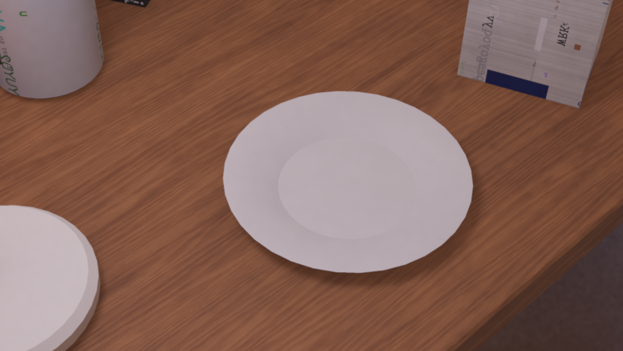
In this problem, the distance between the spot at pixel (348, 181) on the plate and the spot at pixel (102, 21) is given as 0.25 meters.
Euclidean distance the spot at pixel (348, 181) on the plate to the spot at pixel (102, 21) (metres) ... 0.25
